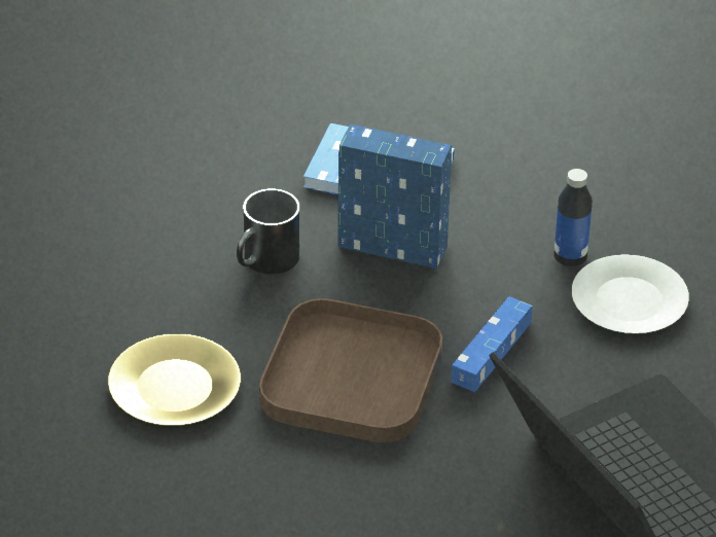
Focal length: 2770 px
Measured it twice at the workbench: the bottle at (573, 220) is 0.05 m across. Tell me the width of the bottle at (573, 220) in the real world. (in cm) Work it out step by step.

True span = 5.0 cm, as given
There's nothing to calculate: the width is 5.0 cm.
